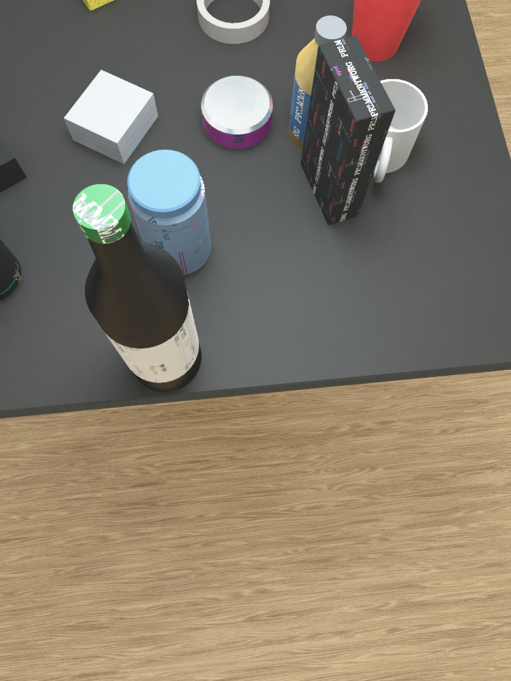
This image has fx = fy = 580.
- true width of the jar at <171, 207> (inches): 2.7
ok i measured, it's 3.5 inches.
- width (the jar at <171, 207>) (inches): 3.5
